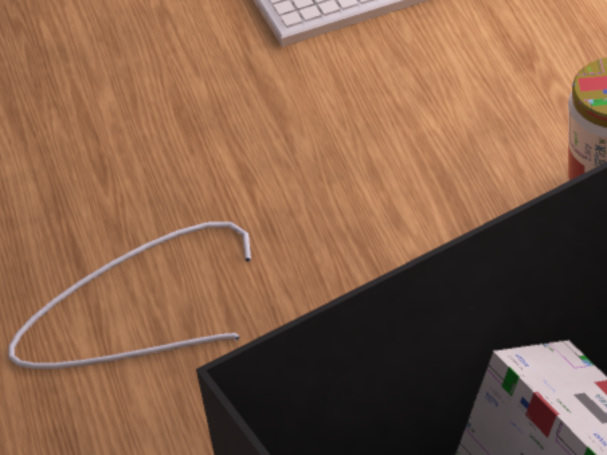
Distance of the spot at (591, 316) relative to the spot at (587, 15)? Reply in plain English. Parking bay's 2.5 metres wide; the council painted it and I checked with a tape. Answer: Close to 0.45 metres.
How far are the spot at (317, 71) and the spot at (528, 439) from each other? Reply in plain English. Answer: About 0.6 metres apart.
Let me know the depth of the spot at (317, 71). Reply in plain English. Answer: The spot at (317, 71) sits about 1.74 metres away.
